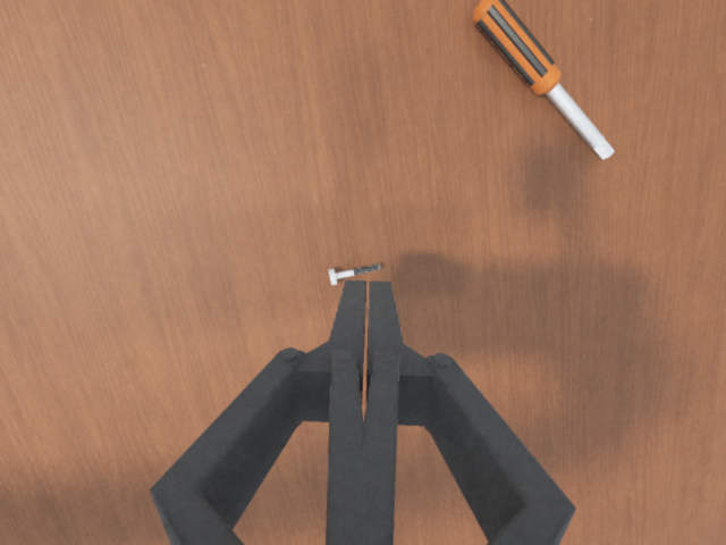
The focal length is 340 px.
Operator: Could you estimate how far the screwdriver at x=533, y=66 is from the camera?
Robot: It's 17.6 cm away.
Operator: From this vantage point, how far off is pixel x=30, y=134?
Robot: Its depth is about 16.3 cm.
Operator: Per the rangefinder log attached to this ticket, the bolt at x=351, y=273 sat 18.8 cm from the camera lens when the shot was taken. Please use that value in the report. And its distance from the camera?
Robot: No need to estimate: it's 18.8 cm.
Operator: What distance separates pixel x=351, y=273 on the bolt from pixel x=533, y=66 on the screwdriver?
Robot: Straight line: 14 cm.
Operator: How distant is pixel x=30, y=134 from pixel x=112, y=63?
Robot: I get 5.1 cm.
